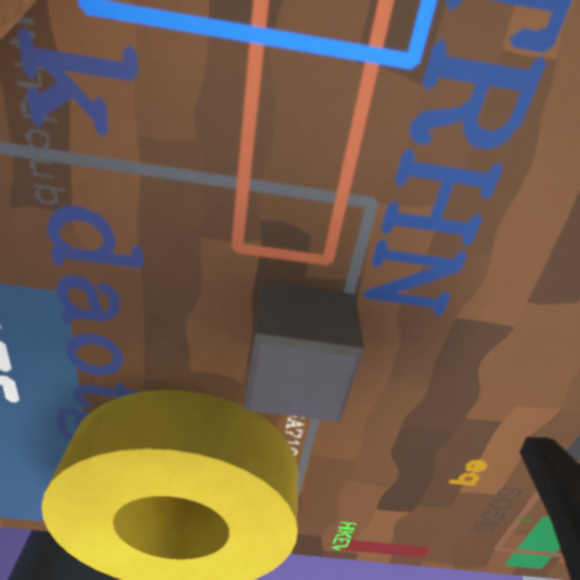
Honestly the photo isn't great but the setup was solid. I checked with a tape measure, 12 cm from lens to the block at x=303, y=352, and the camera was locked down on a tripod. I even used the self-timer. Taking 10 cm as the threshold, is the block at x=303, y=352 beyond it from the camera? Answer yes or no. Yes
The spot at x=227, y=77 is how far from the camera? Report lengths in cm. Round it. The camera is 11 cm from the spot at x=227, y=77.
